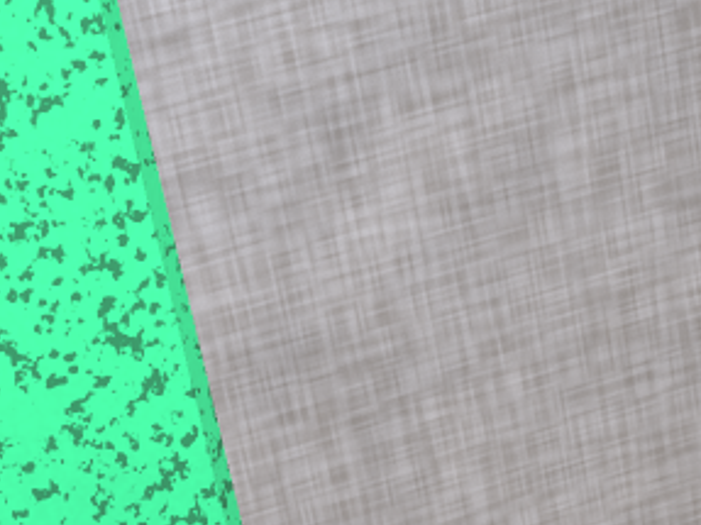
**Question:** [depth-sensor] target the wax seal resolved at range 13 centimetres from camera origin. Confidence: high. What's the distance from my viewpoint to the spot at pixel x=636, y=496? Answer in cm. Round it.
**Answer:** It's 88 centimetres away.

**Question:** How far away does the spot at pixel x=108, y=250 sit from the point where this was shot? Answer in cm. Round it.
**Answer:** 13 centimetres from the camera.

